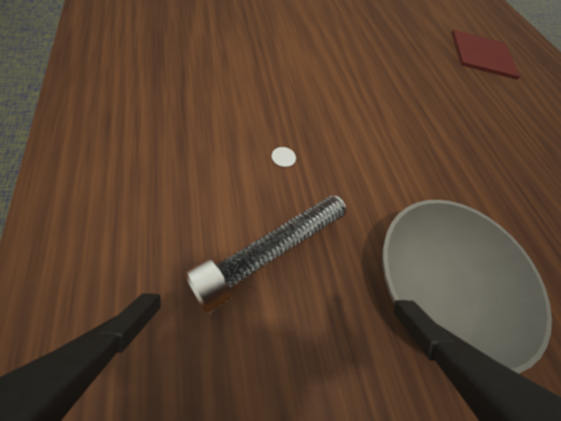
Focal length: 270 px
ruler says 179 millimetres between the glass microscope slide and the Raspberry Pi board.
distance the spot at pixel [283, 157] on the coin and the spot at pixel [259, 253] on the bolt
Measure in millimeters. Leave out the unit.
106
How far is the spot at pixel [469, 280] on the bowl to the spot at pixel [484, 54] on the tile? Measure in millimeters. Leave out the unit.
367
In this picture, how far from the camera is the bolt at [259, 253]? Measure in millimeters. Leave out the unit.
184
